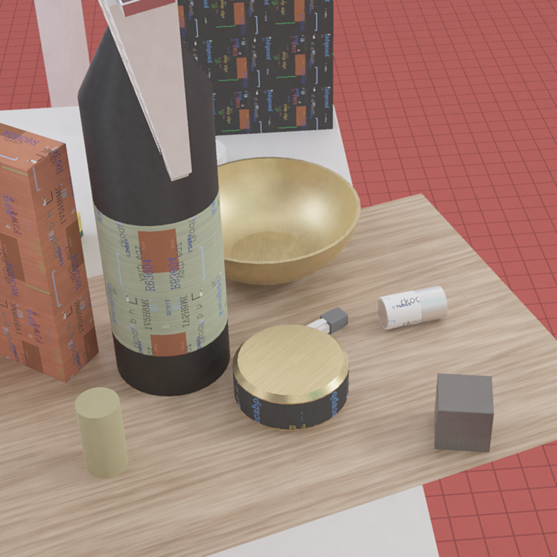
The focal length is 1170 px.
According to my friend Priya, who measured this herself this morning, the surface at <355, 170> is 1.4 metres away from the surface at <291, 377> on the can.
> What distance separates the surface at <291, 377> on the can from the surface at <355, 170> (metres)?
1.4 metres
